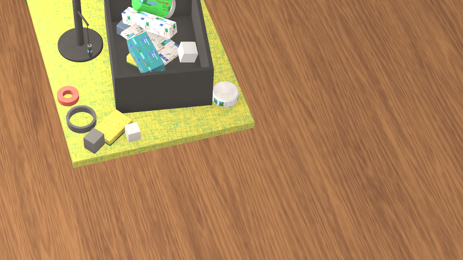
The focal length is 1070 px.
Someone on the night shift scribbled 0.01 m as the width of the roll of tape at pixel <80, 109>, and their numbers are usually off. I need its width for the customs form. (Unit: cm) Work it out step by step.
Distance ≈ 326.4 cm
Edges: (66, 119), (96, 119)
Apparent size = 96 - 66 = 30 px
Physical size = distance × apparent size / focal length = 326.4 × 30 / 1070 = 9.2 cm
